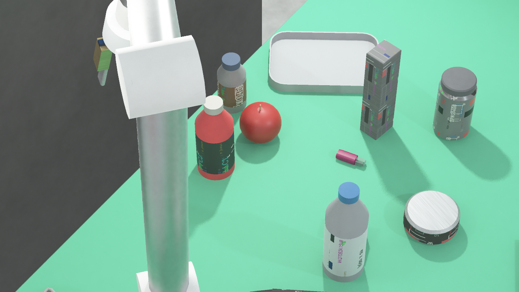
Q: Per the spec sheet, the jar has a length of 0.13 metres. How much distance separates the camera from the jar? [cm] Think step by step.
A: Physical size = 13.0 cm (your figure)
Edges: (449, 140), (460, 67)
Size in the image = sqrt((460 - 449)^2 + (140 - 67)^2) = 74 px
Focal length: about 1240 px
Distance = focal length * physical size / size in the image = 1240 * 13.0 / 74 = 217.8 cm
